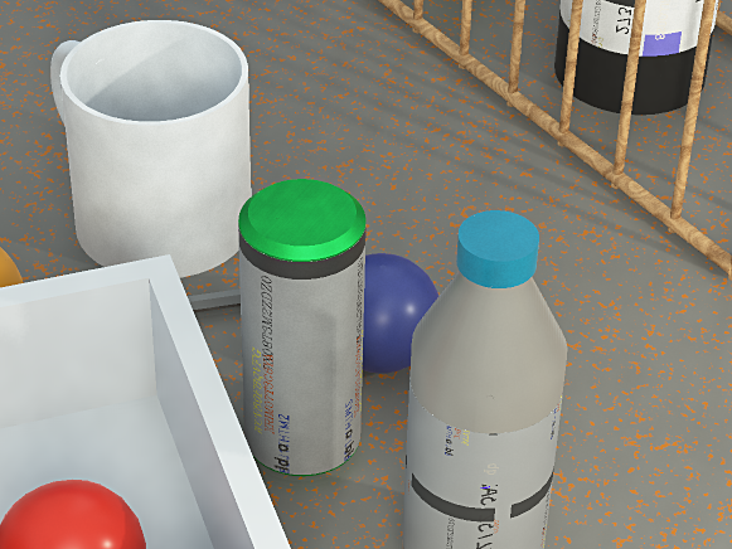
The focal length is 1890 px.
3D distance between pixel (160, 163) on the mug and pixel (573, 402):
22.8cm
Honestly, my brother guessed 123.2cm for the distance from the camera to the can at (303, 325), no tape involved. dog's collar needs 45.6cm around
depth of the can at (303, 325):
78.8cm
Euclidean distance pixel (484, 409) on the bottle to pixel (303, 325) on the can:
10.6cm
